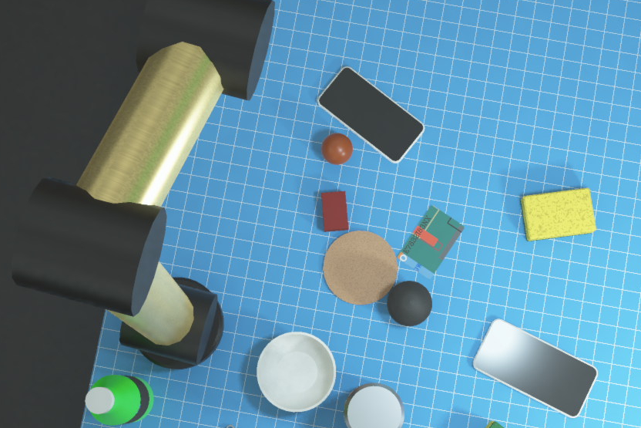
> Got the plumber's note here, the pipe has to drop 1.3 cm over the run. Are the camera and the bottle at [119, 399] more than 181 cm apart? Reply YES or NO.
NO
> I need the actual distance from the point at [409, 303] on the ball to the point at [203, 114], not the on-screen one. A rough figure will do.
Roughly 63 cm.
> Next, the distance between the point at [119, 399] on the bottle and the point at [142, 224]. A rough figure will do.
54 cm
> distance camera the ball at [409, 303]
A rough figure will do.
Estimated at 160 cm.
